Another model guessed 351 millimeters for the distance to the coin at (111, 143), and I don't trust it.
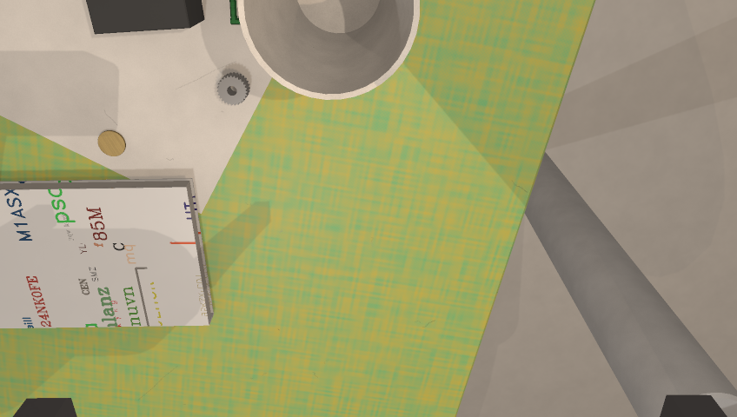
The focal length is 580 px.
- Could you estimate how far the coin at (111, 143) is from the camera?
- around 430 millimeters
